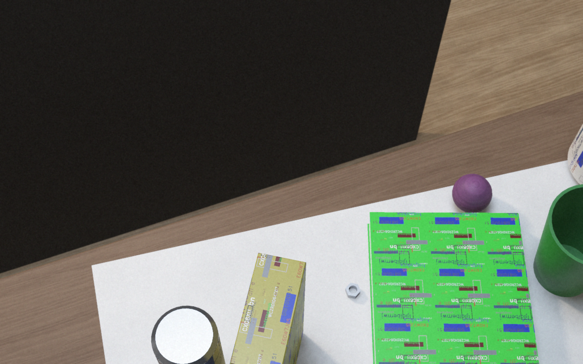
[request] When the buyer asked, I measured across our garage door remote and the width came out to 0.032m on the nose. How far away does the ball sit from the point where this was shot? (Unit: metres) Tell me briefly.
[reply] Roughly 0.837m from the viewpoint.
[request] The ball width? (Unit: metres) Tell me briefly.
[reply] Roughly 0.039m.
